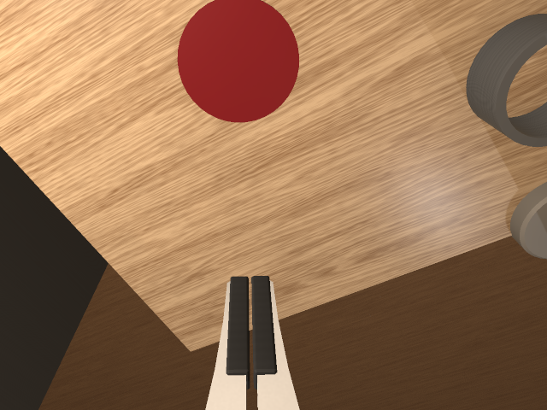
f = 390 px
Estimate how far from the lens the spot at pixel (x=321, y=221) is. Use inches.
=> 16.2
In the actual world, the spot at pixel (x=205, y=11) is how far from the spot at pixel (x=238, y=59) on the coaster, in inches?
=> 1.7
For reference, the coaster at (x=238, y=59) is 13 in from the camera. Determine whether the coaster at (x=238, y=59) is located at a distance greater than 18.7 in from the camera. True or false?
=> false
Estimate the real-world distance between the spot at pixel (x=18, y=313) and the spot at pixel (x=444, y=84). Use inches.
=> 27.3
